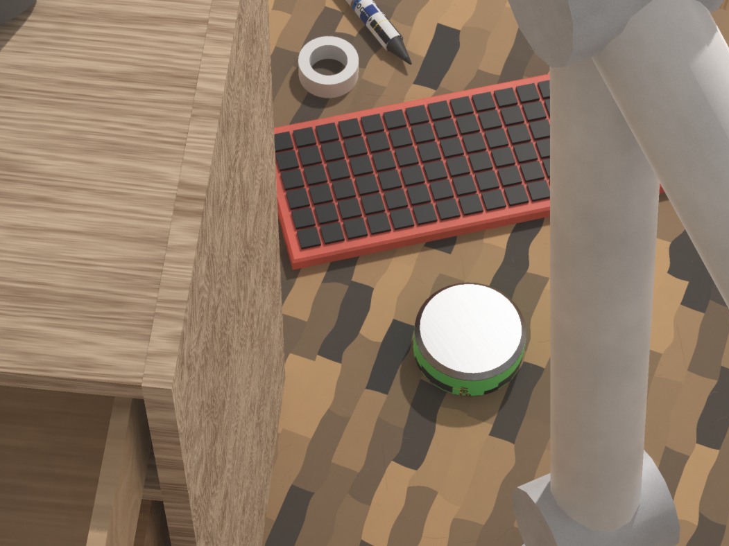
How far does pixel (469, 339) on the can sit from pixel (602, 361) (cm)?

37.8cm

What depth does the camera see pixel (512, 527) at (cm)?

138.9cm

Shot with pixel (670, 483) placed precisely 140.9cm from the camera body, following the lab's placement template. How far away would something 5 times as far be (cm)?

704.5cm

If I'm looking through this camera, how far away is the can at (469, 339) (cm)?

143cm

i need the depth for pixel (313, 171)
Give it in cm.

152.7cm

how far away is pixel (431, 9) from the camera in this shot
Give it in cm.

163.6cm

